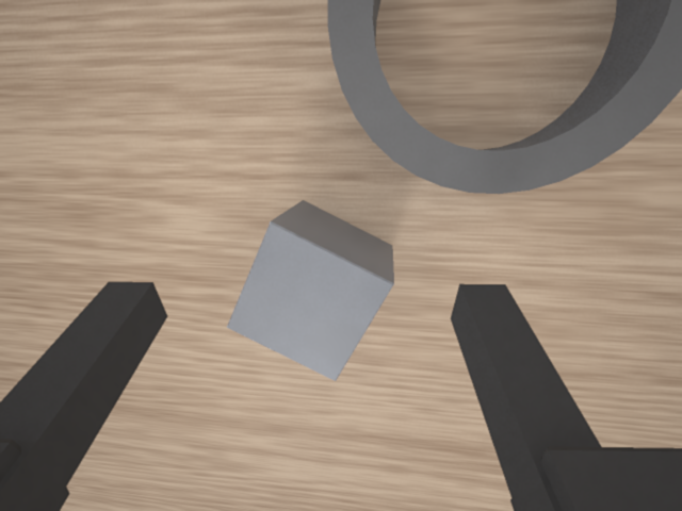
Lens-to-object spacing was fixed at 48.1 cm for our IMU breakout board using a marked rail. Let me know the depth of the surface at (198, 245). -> ~15.2 cm.
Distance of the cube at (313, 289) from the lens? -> ~10.4 cm.
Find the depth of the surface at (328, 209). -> ~13.8 cm.
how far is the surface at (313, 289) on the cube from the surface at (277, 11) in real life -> ~9.9 cm.
